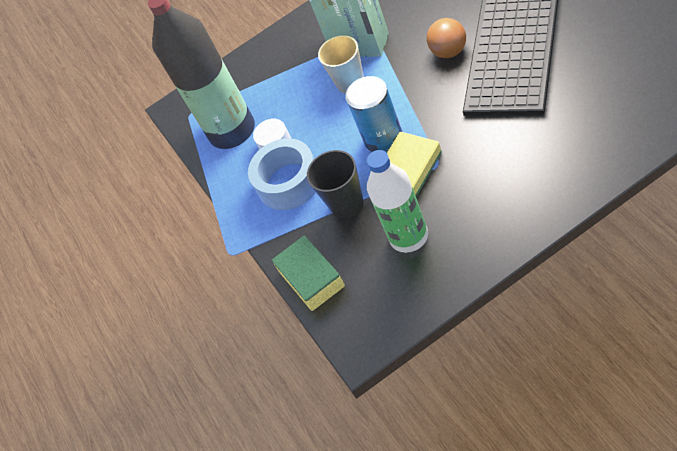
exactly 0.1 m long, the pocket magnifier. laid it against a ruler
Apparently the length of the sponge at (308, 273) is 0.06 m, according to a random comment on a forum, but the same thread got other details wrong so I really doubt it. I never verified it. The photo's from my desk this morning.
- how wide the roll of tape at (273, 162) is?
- About 0.1 m across.
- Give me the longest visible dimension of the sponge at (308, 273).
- 0.1 m end to end.
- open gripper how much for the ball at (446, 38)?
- It measures about 0.06 m.
